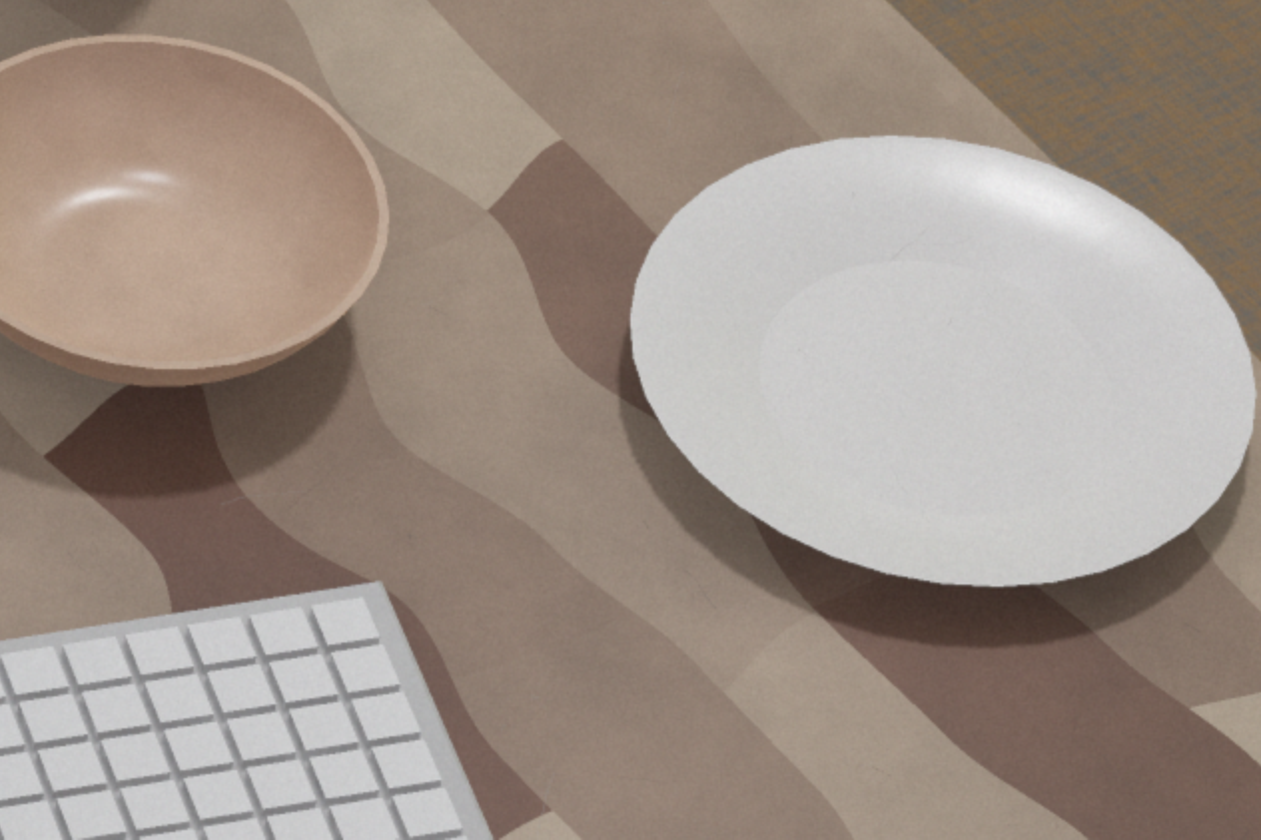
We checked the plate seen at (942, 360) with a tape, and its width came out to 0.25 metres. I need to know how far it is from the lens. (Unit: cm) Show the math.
Real size = 25.0 cm (your figure)
Edge pixels: (634, 304), (1252, 417)
Size in the image = sqrt((1252 - 634)**2 + (417 - 304)**2) = 628 px
Focal length ~ 9210 px
Distance = focal length * real size / size in the image = 9210 * 25.0 / 628 = 366.6 cm
